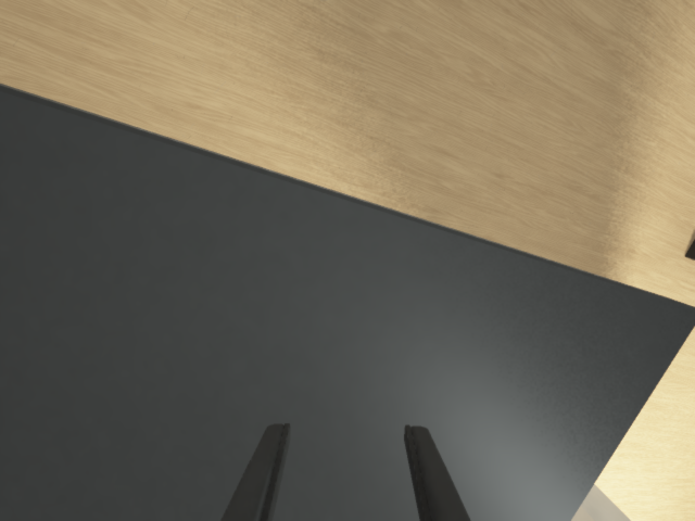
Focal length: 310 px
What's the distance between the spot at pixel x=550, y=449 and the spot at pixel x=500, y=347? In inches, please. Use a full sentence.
The spot at pixel x=550, y=449 and the spot at pixel x=500, y=347 are 5 inches apart.
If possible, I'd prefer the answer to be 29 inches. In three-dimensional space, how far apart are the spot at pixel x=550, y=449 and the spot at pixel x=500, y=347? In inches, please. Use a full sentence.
The Euclidean distance from the spot at pixel x=550, y=449 to the spot at pixel x=500, y=347 measures 5 inches.
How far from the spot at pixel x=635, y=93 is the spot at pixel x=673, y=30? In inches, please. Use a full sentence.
Measured in 3D, the distance from the spot at pixel x=673, y=30 to the spot at pixel x=635, y=93 is 7 inches.
